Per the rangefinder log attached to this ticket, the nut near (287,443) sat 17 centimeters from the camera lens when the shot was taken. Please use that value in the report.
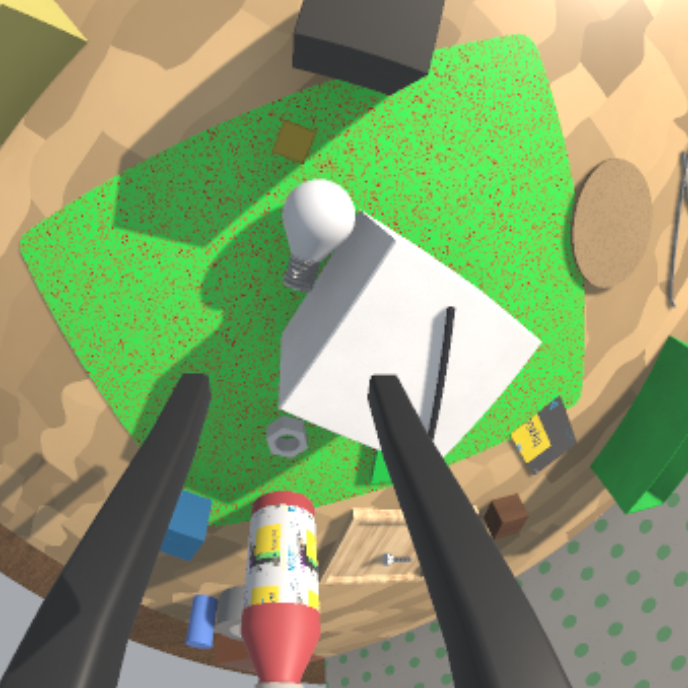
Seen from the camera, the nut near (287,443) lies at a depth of 17 centimeters.
